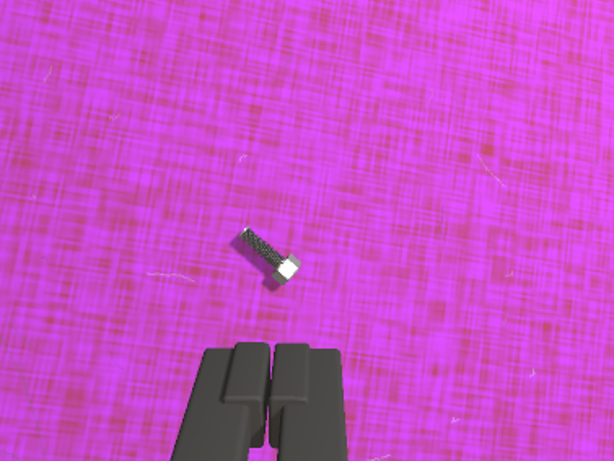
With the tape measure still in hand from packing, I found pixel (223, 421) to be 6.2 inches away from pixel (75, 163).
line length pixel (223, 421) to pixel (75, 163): 6.2 inches
